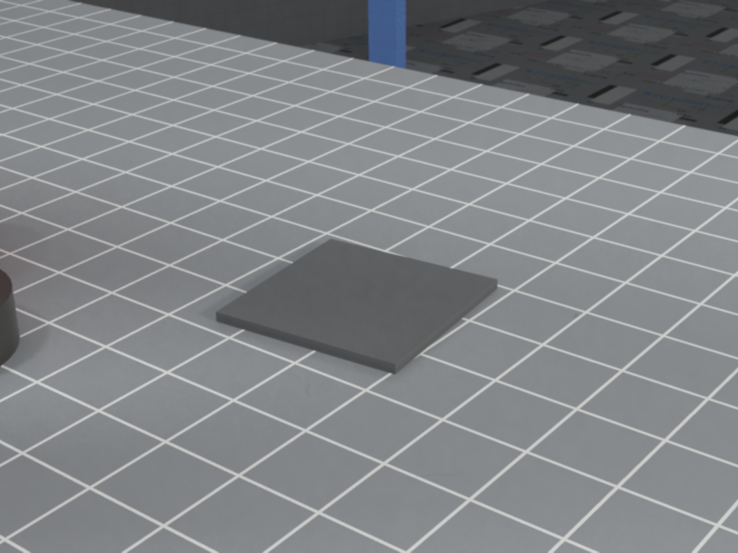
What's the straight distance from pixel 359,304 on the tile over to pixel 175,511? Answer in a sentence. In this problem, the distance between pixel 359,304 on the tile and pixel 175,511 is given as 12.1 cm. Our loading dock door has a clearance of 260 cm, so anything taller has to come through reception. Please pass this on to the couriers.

As the crow flies, pixel 359,304 on the tile to pixel 175,511 is 12.1 cm.

